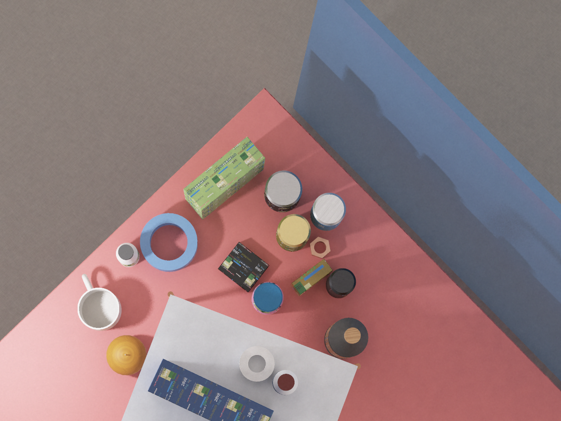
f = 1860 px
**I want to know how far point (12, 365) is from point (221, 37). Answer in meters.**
Point (12, 365) and point (221, 37) are 1.33 m apart.

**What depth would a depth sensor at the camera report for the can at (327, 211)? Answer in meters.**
The distance between the lens and the can at (327, 211) is 3.69 m.

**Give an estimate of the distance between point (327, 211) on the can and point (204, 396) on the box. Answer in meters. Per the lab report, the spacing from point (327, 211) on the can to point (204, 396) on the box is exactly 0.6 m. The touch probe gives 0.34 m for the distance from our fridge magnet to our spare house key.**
The segment joining point (327, 211) on the can and point (204, 396) on the box has a length of 0.6 m.

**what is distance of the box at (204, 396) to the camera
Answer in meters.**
Seen from the camera, the box at (204, 396) lies at a depth of 3.27 m.

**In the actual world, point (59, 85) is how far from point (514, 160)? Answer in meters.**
The 3D distance between point (59, 85) and point (514, 160) comes to 1.81 m.

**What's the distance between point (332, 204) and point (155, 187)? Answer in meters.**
The vector from point (332, 204) to point (155, 187) has a length of 1.14 m.

